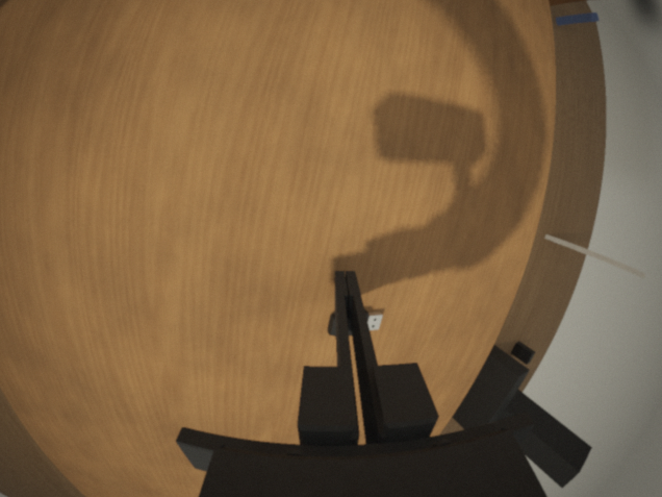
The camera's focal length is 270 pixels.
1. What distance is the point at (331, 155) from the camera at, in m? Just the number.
0.133
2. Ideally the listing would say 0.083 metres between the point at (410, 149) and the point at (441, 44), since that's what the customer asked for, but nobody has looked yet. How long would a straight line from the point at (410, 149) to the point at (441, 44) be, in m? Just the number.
0.086
